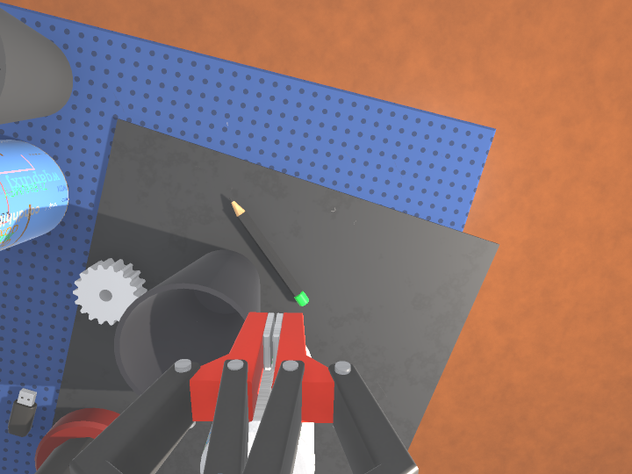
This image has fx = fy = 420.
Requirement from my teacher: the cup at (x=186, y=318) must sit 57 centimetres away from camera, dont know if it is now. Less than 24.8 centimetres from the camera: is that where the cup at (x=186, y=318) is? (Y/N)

N

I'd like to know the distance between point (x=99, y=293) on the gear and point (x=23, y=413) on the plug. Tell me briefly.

About 14.1 centimetres apart.

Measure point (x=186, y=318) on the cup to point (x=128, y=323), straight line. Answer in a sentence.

My estimate is 7.8 centimetres.

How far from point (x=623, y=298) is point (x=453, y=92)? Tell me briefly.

About 86.5 centimetres apart.

